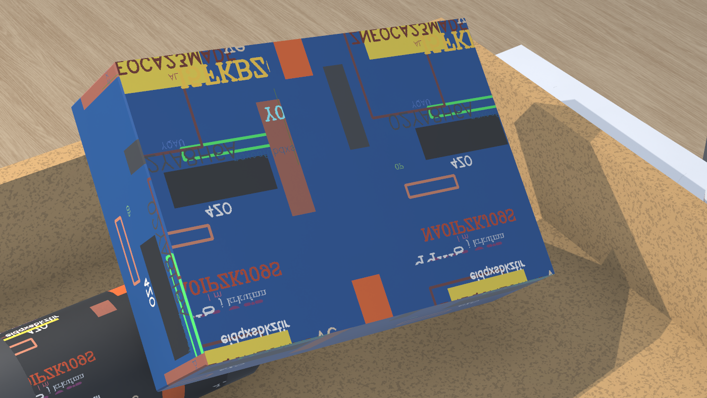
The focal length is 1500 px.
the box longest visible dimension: 0.213 m
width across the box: 0.149 m
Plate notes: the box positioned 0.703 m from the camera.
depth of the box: 0.703 m
